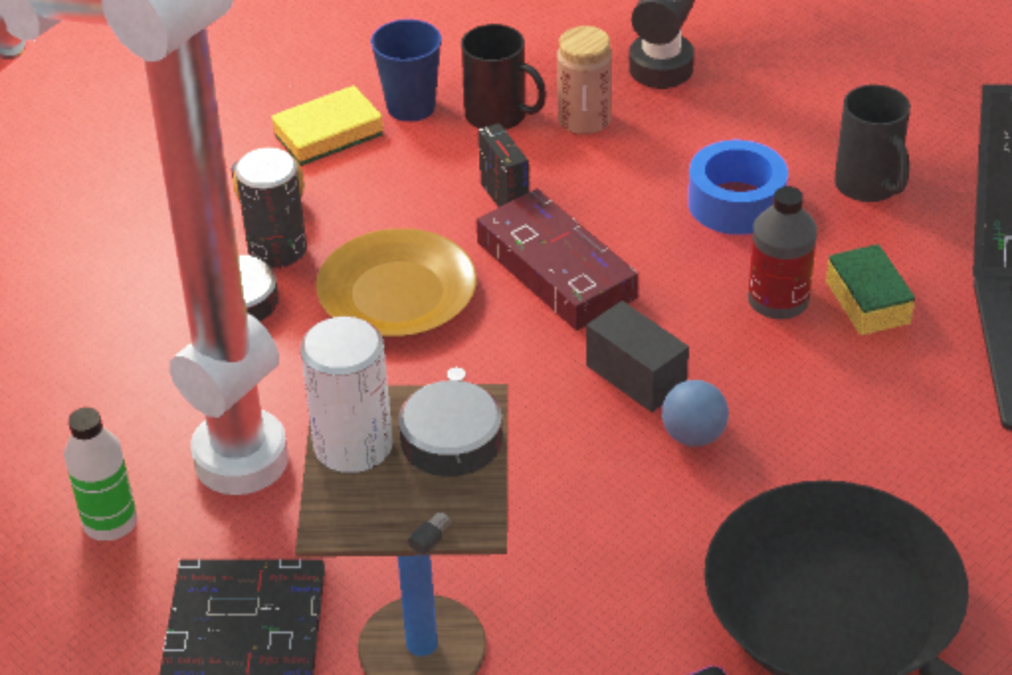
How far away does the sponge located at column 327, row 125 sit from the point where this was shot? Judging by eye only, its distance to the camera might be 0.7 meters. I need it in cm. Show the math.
Real size ≈ 11.7 cm
Endpoints: (282, 142), (372, 108)
Size in pixels = √((372 - 282)² + (142 - 108)²) = 96 px
Focal length ≈ 1970 px
Depth = focal length × real size / size in pixels = 1970 × 11.7 / 96 = 240.1 cm
